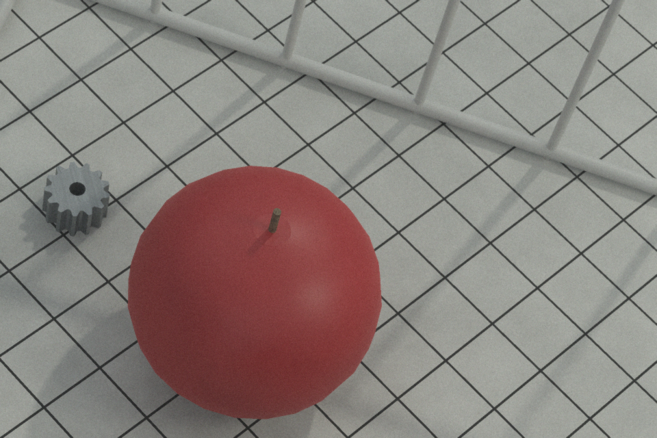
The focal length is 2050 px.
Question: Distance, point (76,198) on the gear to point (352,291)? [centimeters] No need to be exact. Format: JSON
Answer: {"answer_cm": 12}

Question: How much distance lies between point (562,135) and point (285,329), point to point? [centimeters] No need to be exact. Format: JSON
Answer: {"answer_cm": 17}

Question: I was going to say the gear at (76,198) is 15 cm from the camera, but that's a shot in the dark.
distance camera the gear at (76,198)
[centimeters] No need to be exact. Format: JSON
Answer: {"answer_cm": 70}

